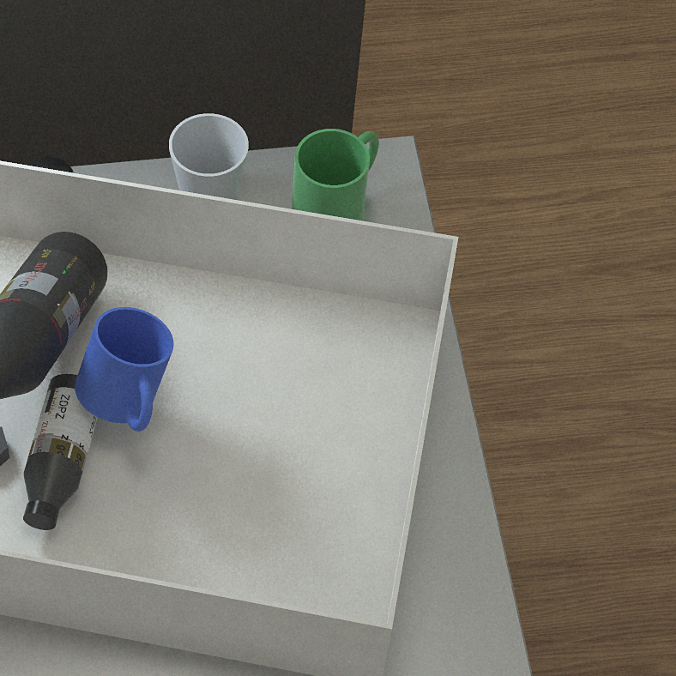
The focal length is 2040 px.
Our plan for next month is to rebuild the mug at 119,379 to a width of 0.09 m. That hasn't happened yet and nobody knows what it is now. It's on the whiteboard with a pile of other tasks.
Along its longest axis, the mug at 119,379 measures 0.1 m.
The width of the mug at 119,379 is 0.07 m.
